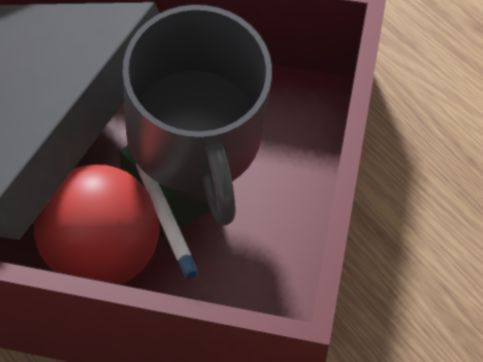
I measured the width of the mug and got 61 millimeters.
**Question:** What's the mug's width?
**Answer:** 61 millimeters

